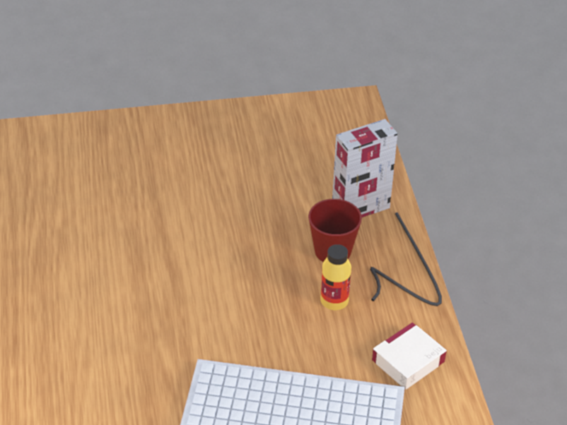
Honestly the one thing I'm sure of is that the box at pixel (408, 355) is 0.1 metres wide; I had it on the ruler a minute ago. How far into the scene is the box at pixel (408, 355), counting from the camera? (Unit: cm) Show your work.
Actual size = 10.0 cm (from the question)
Edges: (385, 371), (431, 339)
Size in the image = √((431 − 385)² + (371 − 339)²) = 56 px
Focal length ≈ 1290 px
Depth = focal length × actual size / size in the image = 1290 × 10.0 / 56 = 230.4 cm
